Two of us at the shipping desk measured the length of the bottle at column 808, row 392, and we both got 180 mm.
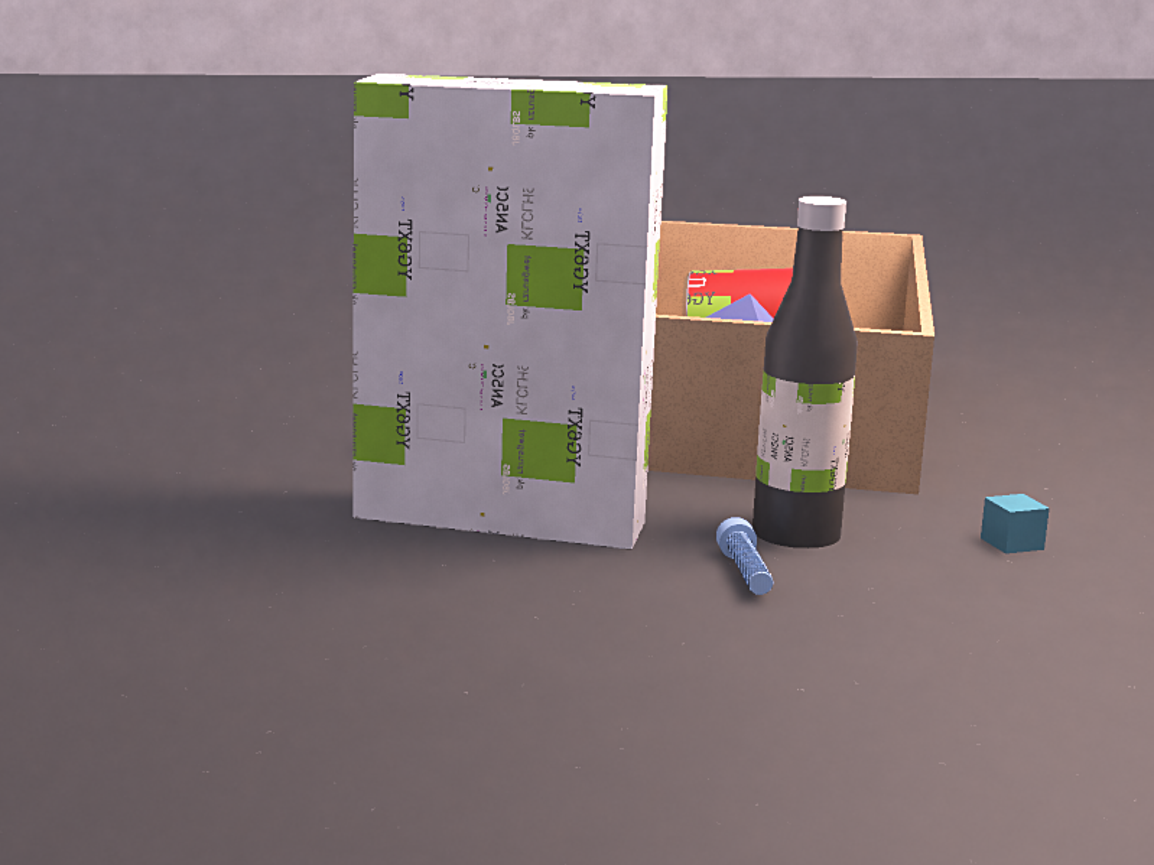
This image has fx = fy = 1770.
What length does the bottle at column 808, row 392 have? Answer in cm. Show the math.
Physical span: about 18.0 cm (as stated)
There's nothing to calculate: the length is 18.0 cm.
